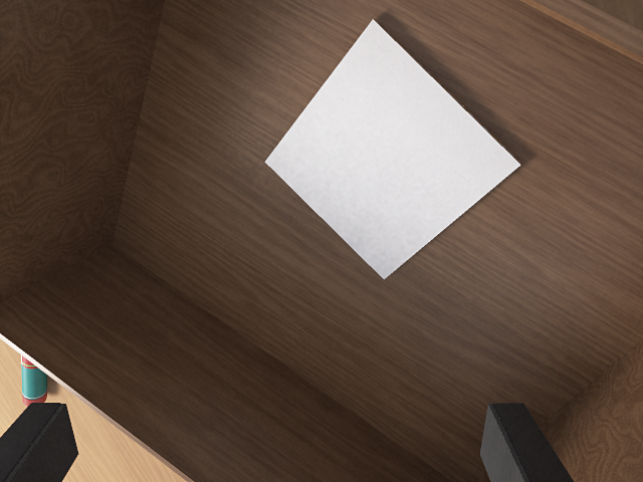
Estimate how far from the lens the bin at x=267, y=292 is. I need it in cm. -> It's about 22.3 cm away.
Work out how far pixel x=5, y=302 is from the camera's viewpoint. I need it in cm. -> I'd say 20.1 cm.
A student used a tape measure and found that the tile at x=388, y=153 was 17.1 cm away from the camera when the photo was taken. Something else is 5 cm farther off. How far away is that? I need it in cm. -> That would be 22.1 cm.
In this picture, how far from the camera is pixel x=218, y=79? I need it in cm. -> The depth is 19 cm.
